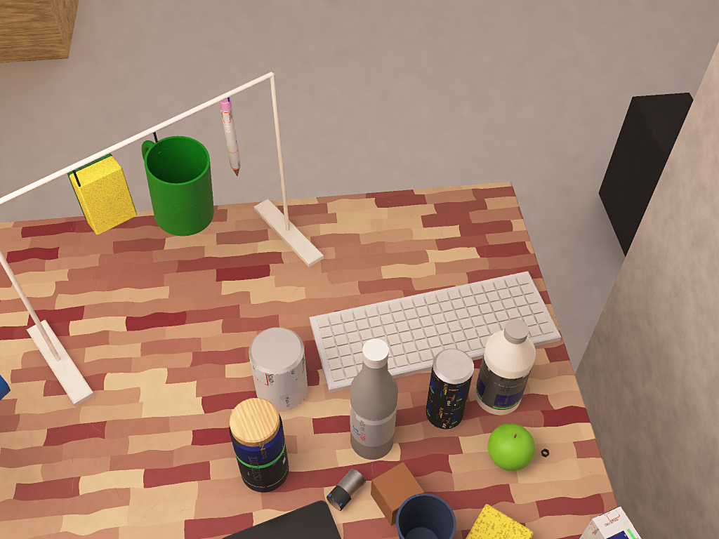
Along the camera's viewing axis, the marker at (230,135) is 1077 millimeters out.
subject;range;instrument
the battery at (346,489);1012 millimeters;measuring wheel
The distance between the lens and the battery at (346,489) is 1012 millimeters.
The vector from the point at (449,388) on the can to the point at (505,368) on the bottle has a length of 79 millimeters.
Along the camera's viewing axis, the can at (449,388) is 1000 millimeters out.
